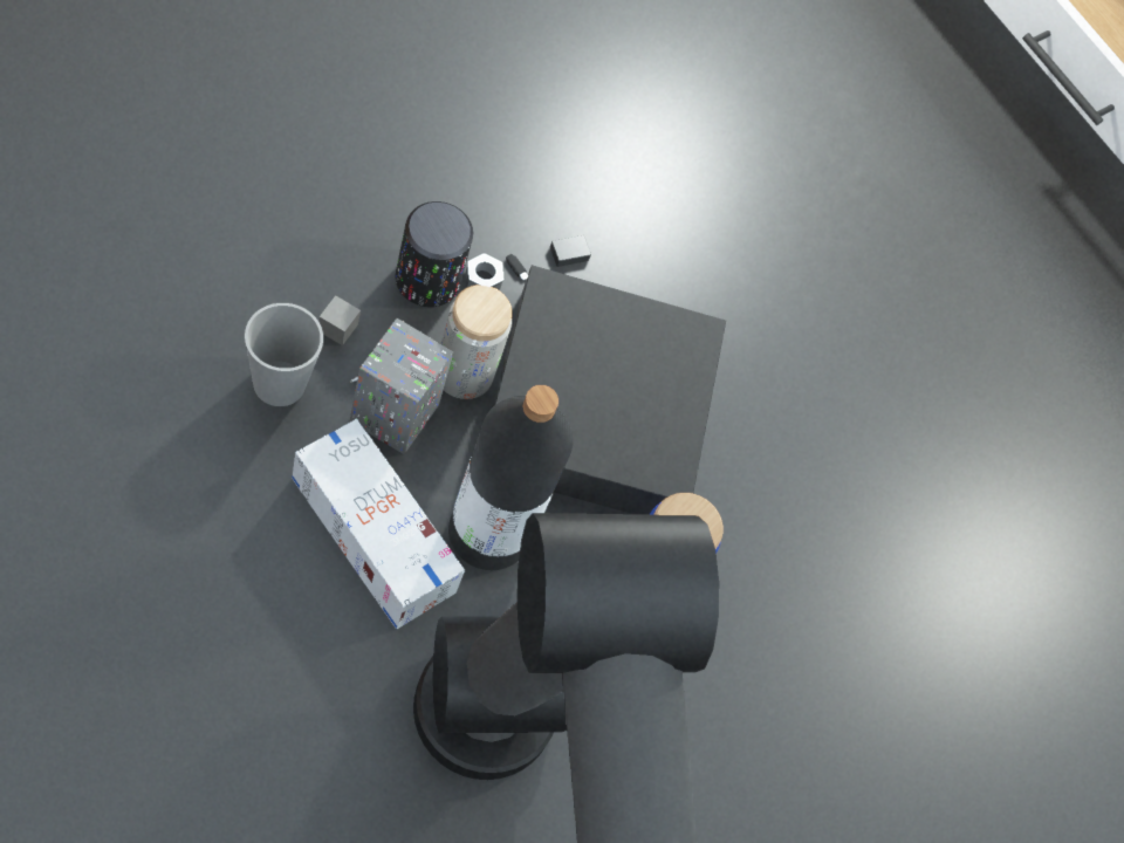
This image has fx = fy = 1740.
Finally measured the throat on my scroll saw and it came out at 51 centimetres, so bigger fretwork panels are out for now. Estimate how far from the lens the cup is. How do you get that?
True span ≈ 7.6 cm
Endpoints: (247, 354), (319, 354)
Apparent span = 319 − 247 = 72 px
Depth = focal length × true span / apparent span = 1740 × 7.6 / 72 = 183.7 cm
